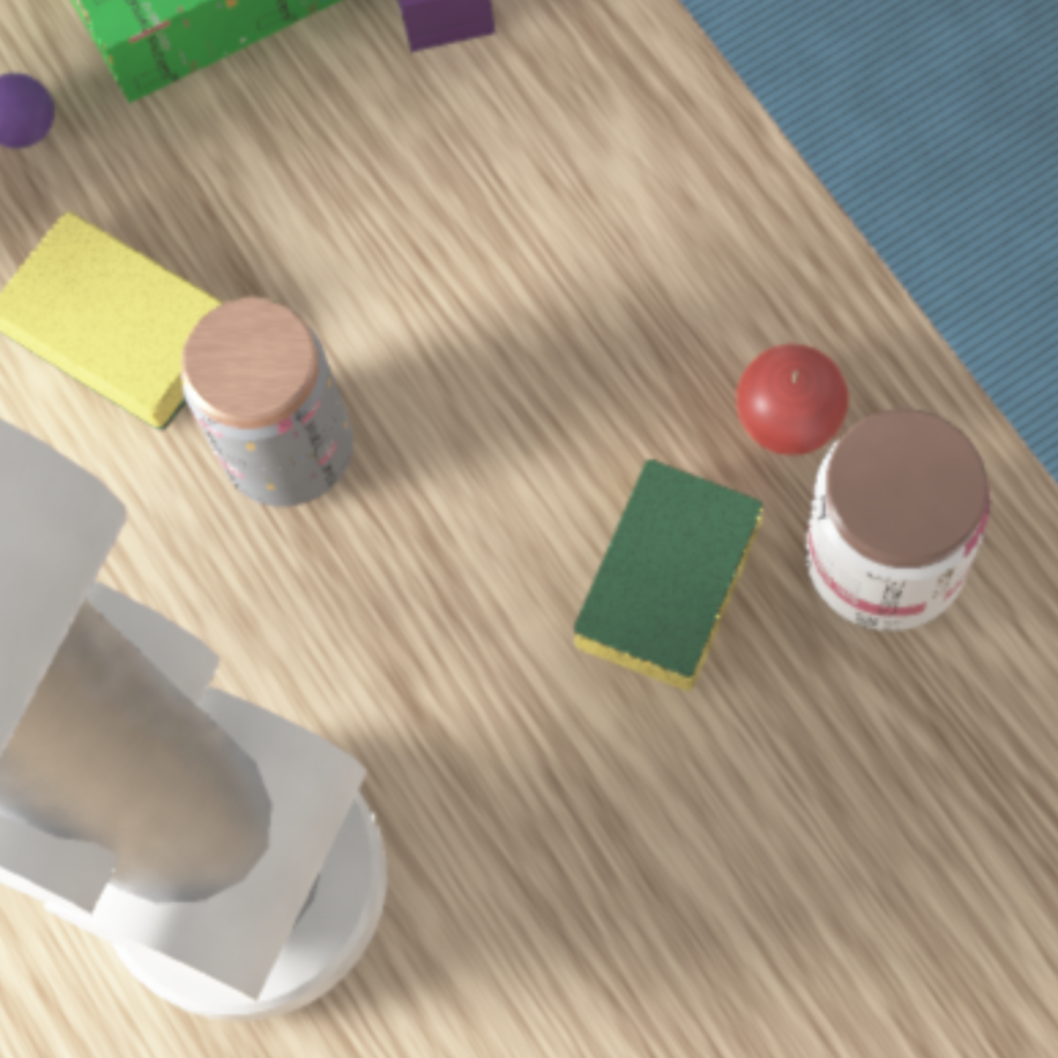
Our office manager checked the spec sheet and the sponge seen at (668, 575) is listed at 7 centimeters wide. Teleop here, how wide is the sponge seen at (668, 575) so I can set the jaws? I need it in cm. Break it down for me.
Actual size ≈ 7.0 cm (given)
There's nothing to calculate: the width is 7.0 cm.
